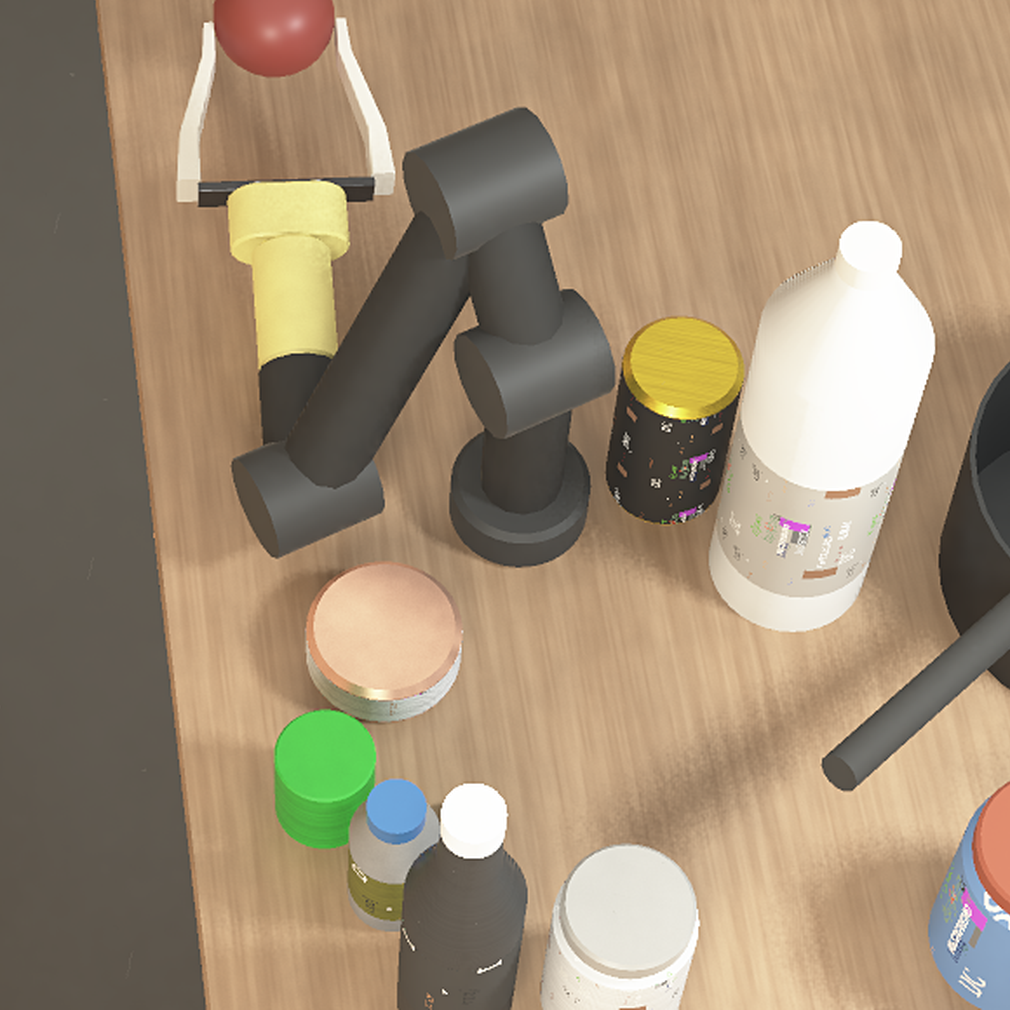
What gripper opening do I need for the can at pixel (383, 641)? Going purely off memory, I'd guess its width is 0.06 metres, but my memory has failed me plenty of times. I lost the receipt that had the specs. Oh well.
approximately 0.08 metres
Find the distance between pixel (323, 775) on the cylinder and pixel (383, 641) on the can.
approximately 0.1 metres
